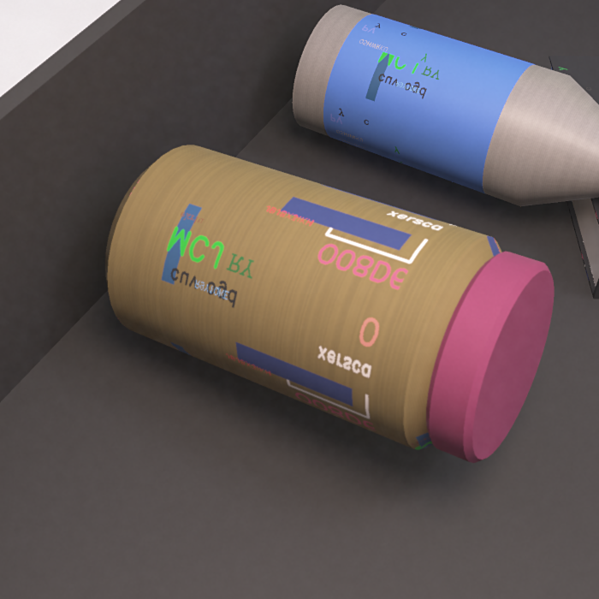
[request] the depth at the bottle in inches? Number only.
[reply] 17.4
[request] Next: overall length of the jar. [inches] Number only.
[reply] 5.8
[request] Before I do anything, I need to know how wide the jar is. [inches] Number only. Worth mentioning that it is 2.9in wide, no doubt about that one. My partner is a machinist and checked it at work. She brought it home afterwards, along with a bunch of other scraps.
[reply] 2.9
